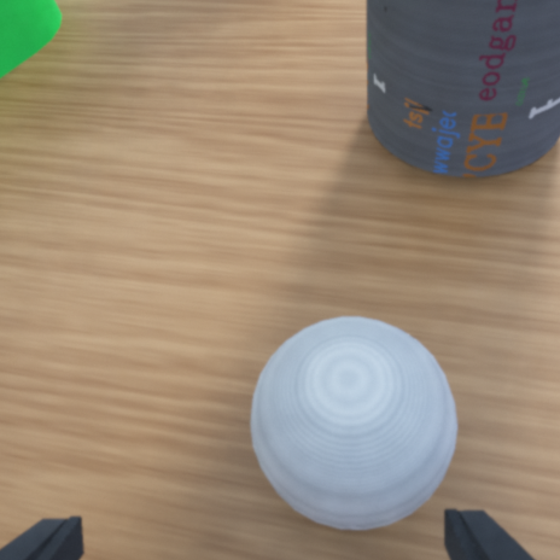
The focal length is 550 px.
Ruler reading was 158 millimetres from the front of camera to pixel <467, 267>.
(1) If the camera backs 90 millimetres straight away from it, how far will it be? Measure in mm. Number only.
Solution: 248
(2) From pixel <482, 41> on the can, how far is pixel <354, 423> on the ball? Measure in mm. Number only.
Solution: 97
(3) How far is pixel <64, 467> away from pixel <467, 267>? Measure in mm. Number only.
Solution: 121
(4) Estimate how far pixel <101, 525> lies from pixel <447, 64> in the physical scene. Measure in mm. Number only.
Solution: 142
